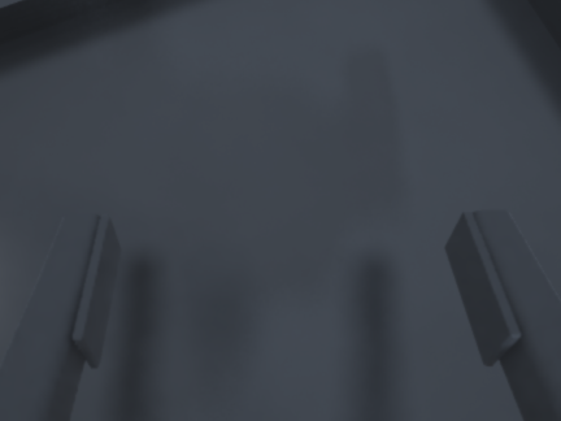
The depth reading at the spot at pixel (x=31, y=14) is 16.3 cm.
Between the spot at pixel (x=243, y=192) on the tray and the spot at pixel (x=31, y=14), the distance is 9.8 cm.
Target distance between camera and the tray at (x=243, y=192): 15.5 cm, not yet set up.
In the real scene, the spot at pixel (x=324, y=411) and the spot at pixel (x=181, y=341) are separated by 4.9 cm, point to point.
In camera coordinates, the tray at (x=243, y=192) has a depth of 17 cm.
